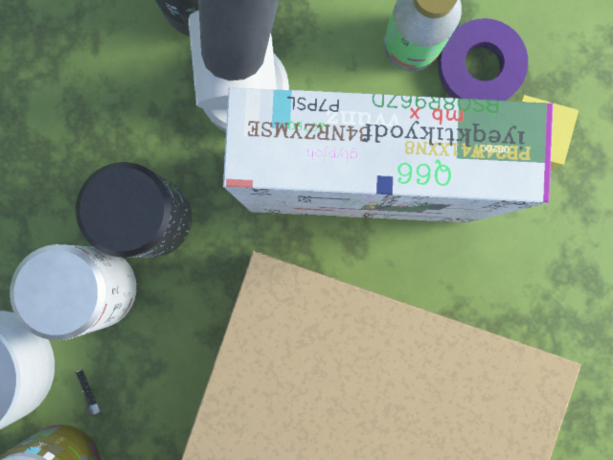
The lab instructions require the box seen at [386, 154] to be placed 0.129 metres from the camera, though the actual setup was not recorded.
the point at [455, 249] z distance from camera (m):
0.741
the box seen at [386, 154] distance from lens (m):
0.491
